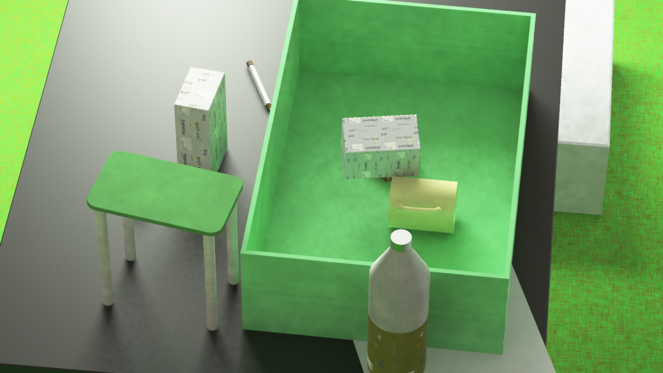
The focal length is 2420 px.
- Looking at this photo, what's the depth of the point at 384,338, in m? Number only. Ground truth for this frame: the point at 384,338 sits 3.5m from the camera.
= 3.5
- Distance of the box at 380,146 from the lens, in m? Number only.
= 3.77
